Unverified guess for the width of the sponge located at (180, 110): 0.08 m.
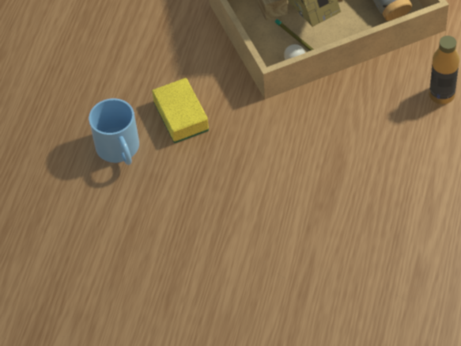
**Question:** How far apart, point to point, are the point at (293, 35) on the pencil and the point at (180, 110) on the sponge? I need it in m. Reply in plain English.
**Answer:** The segment joining the point at (293, 35) on the pencil and the point at (180, 110) on the sponge has a length of 0.28 m.

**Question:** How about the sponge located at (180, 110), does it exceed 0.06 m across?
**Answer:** yes

